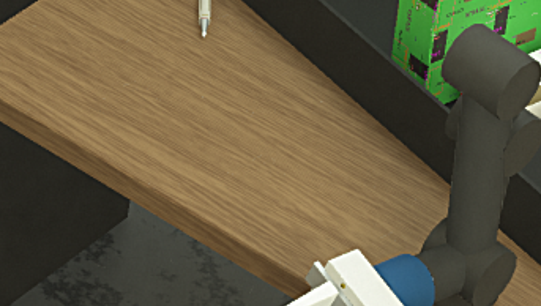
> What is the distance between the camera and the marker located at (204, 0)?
3.63 m
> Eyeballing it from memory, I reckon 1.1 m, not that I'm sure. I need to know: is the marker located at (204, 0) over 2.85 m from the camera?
yes
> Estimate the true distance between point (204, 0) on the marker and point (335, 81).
0.16 m
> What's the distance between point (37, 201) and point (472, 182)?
1.22 m
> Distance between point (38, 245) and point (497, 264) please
1.25 m
